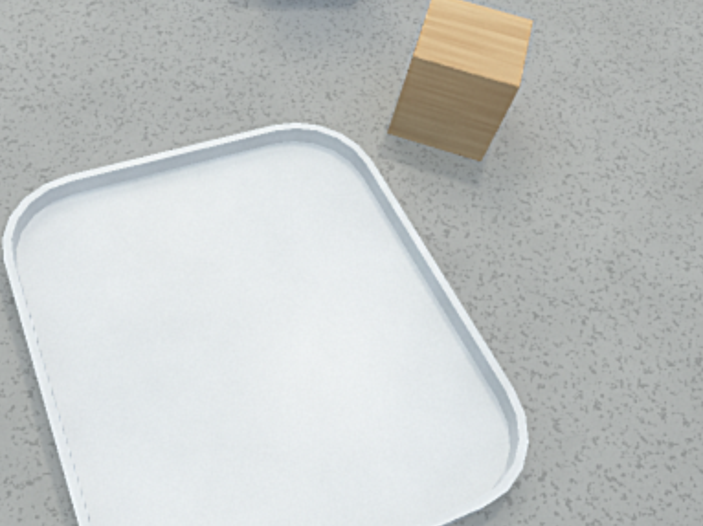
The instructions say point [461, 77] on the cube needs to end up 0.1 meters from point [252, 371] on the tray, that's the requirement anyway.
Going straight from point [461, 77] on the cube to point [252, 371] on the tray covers 0.14 meters.
